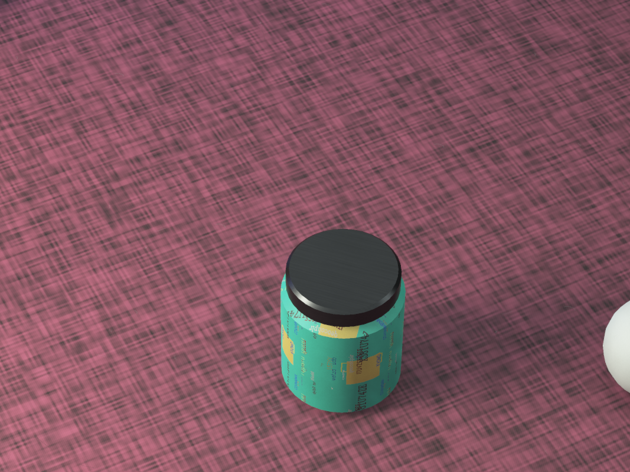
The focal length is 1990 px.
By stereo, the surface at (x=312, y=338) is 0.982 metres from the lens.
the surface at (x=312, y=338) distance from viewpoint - 0.982 metres
